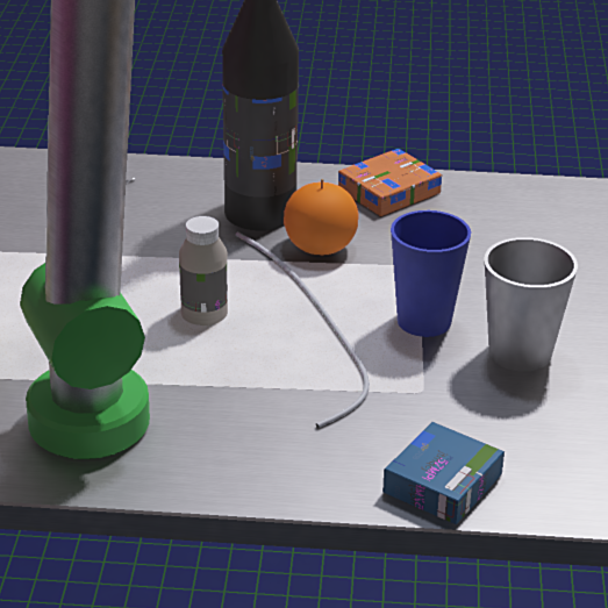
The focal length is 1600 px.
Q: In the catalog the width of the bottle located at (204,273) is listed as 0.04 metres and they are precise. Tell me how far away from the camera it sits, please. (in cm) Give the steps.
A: Real span: about 4.0 cm (from the question)
Edges: (179, 270), (227, 270)
Span in pixels = 227 - 179 = 48 px
Depth = focal length * real span / span in pixels = 1600 * 4.0 / 48 = 133.3 cm
